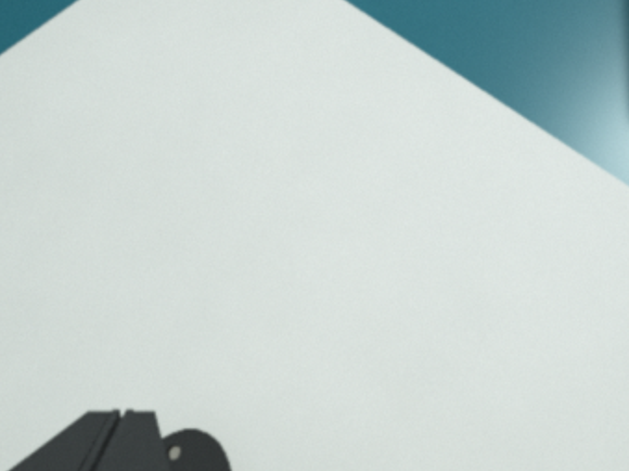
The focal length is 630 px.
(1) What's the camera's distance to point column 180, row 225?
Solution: 21.8 cm
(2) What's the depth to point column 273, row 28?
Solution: 25.5 cm
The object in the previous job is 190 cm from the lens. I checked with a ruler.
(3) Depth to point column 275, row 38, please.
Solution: 25.3 cm
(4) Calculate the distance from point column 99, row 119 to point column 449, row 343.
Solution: 15.6 cm
